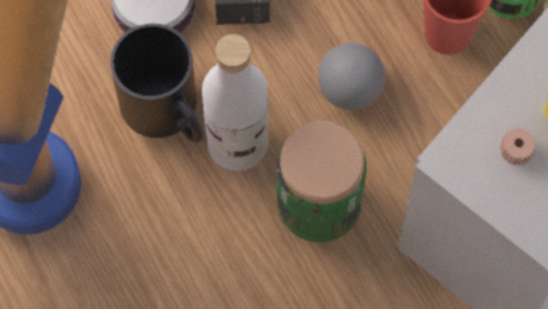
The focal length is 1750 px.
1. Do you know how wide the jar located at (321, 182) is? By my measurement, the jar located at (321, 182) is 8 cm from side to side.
8 cm
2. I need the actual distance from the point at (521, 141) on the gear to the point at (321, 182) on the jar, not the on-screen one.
~21 cm
